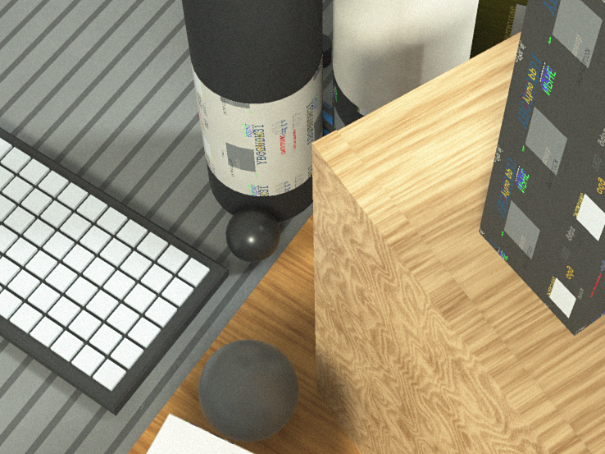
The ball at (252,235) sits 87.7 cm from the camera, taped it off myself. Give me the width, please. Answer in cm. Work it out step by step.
Depth ≈ 87.7 cm (your figure)
Edge pixels: (225, 234), (279, 234)
Size in pixels = 279 − 225 = 54 px
Focal length ≈ 1220 px
Real size = depth × size in pixels ÷ focal length = 87.7 × 54 ÷ 1220 = 3.9 cm
